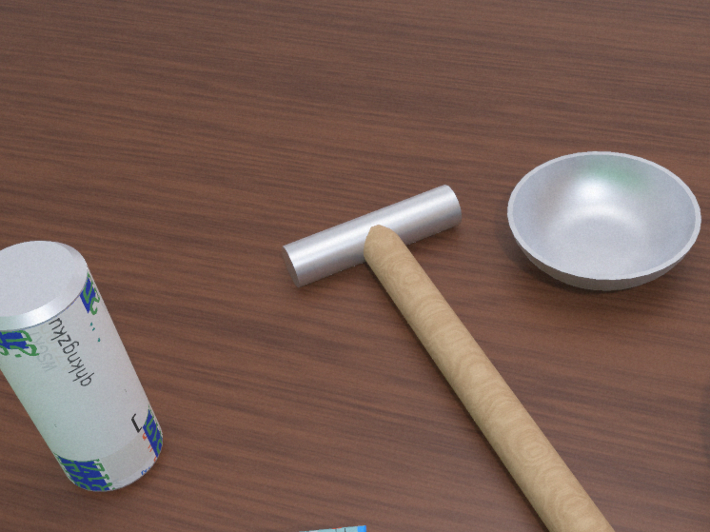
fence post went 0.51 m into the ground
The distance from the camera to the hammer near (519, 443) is 0.454 m.
